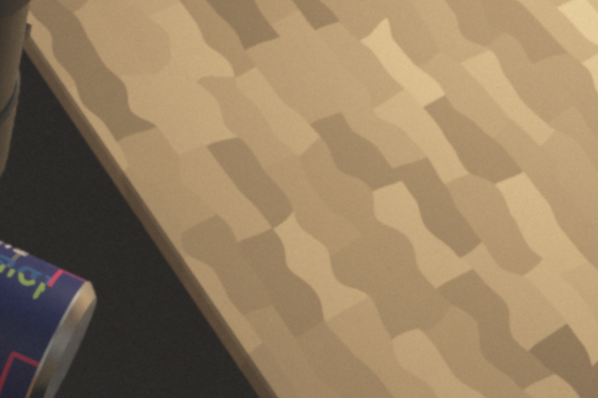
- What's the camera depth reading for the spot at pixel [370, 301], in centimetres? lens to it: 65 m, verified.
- That 65 m doesn't fit this picture. I'd estimate 65cm.
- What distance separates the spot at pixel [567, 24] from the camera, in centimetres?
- 75.2cm
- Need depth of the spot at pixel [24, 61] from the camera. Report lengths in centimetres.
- 167.4cm
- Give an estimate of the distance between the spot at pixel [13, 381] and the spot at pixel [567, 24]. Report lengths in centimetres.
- 46.1cm
